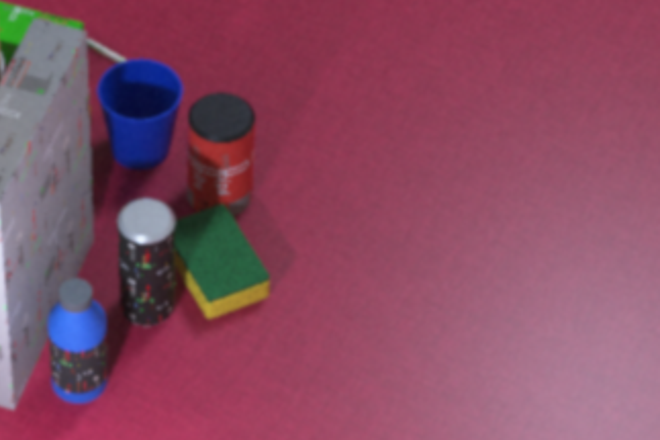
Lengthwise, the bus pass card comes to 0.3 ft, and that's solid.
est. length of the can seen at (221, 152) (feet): 0.4
